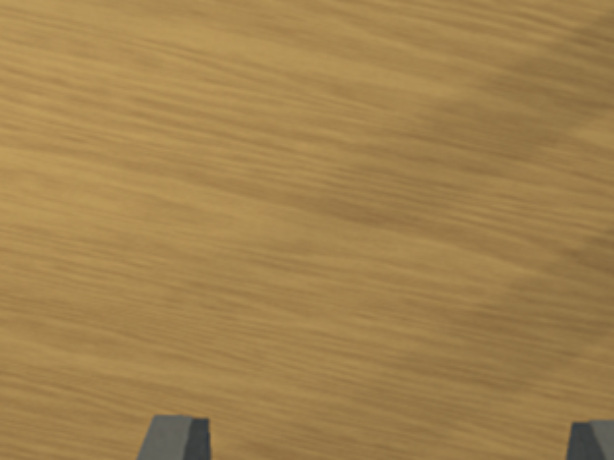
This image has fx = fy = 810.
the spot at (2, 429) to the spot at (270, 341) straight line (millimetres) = 261
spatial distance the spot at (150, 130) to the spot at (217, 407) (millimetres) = 252
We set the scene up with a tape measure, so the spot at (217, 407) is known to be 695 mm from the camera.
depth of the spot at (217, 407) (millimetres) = 695
